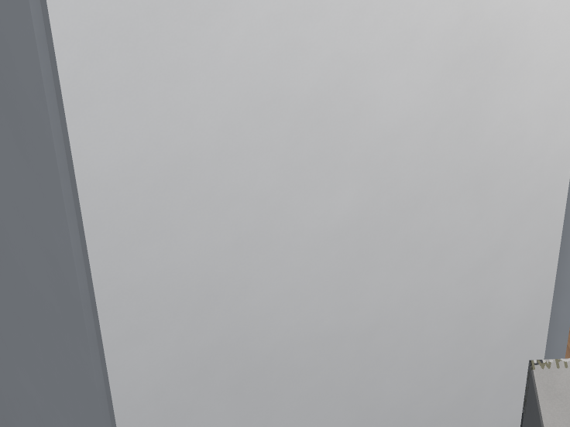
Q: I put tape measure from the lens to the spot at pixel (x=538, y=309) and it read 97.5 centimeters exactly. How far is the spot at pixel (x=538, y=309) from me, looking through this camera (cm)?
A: The scene depth at the spot at pixel (x=538, y=309) is 97.5 centimeters.
